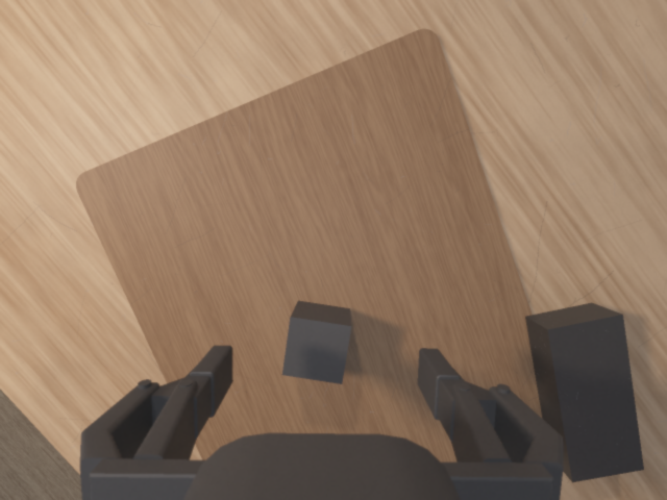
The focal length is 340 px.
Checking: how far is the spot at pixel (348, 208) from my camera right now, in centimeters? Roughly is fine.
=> 23
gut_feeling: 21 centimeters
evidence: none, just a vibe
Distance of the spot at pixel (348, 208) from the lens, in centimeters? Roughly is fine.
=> 23
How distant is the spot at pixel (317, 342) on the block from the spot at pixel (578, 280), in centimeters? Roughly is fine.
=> 19
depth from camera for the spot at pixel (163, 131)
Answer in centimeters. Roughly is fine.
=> 23
